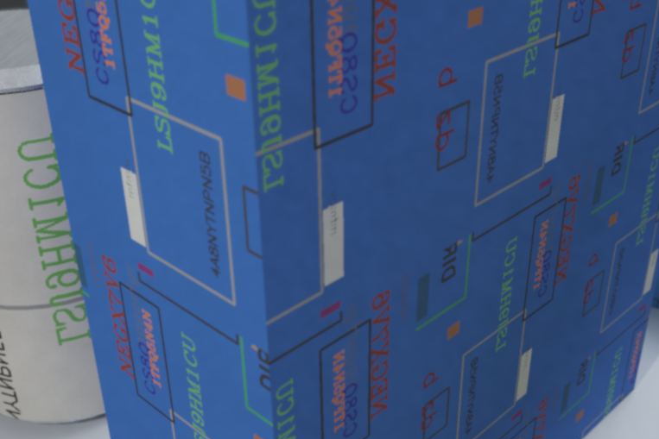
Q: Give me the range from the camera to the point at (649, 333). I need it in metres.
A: 0.331 m
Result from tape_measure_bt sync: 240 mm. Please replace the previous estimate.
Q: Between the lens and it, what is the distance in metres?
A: 0.24 m
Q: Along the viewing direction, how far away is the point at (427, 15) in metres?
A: 0.109 m
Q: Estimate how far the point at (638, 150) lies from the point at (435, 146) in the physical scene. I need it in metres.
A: 0.068 m
